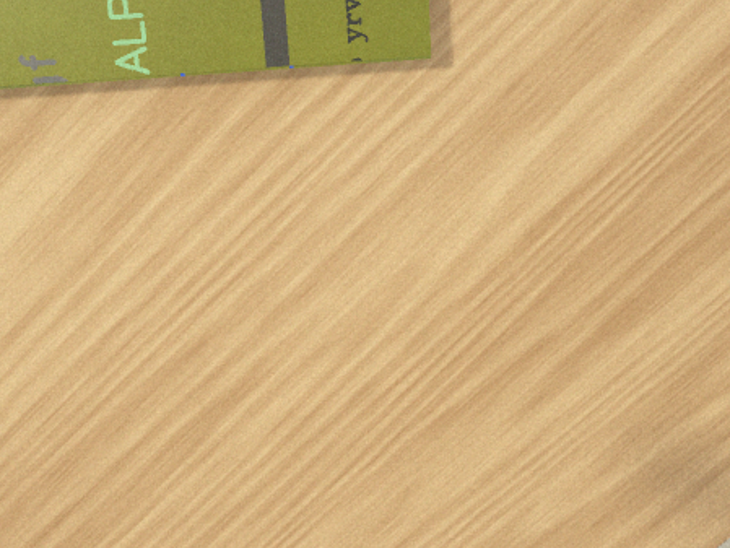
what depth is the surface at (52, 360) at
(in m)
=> 0.356m, roughly.
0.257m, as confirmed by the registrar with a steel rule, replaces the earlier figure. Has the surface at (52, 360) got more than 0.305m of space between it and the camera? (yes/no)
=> no
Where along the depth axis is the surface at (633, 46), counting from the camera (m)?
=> The camera is 0.239m from the surface at (633, 46).
